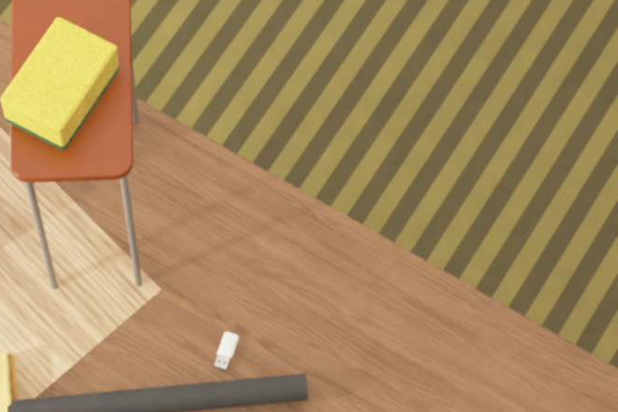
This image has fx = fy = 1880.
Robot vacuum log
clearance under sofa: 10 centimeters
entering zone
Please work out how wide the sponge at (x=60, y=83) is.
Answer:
Around 6 centimeters, I'd say.
